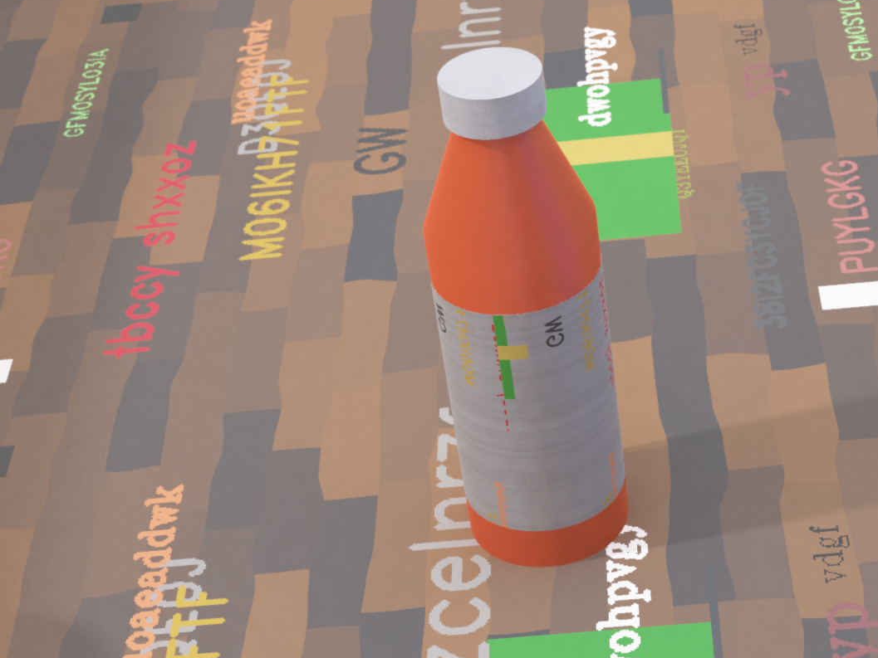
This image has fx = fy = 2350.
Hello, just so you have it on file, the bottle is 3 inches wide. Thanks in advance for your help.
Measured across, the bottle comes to 3 inches.
